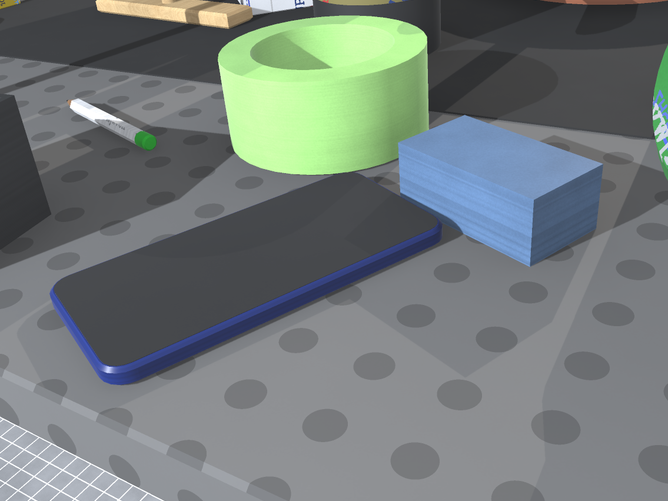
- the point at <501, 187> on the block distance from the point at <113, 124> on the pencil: 0.248 m
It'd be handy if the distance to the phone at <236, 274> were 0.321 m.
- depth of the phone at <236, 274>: 0.301 m
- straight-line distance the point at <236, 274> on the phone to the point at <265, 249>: 0.02 m
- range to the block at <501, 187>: 0.299 m
